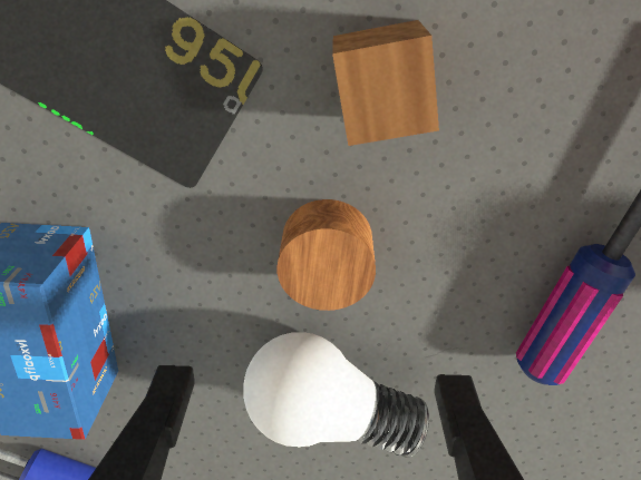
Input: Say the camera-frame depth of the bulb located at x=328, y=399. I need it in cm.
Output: 19.6 cm.
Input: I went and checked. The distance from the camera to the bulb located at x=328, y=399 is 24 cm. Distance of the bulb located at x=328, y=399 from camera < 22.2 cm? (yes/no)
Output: No.
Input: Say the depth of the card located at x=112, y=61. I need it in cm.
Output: 20.9 cm.
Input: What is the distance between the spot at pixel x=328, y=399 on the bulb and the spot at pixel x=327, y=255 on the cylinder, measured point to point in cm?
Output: 6.9 cm.
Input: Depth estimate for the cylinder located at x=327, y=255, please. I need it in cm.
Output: 22.3 cm.
